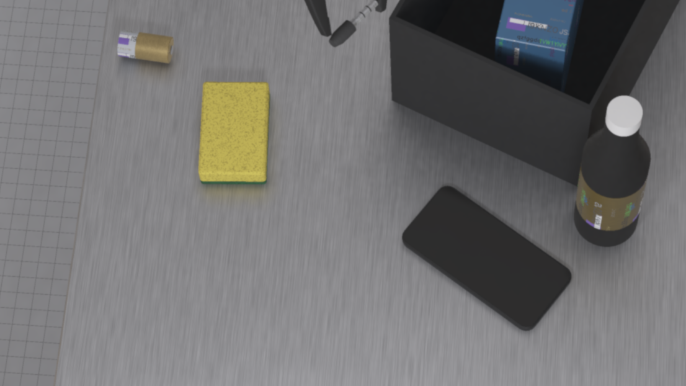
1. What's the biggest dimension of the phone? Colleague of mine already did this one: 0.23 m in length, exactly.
0.23 m.
